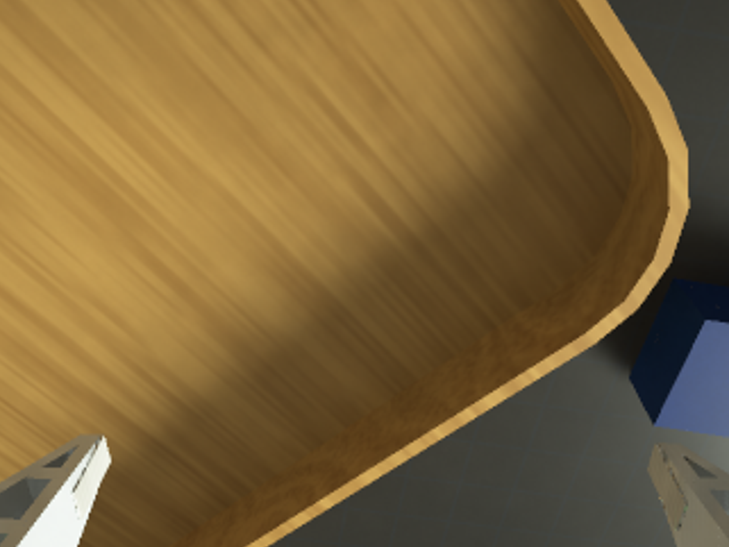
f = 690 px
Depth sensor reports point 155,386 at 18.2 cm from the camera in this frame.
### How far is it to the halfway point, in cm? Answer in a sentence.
Going by the figure you gave, it's 9.1 cm.

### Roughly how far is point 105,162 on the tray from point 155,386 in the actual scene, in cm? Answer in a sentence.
It comes to 6.1 cm.

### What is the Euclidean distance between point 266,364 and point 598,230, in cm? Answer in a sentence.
It comes to 8.7 cm.

